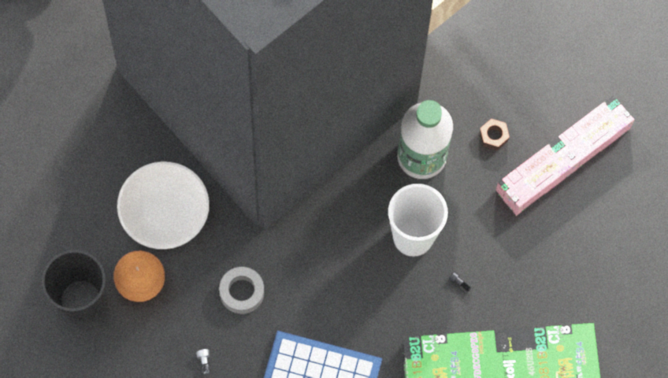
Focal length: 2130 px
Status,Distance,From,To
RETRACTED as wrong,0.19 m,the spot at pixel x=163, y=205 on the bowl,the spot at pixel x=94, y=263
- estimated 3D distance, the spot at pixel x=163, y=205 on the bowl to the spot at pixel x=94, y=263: 0.14 m
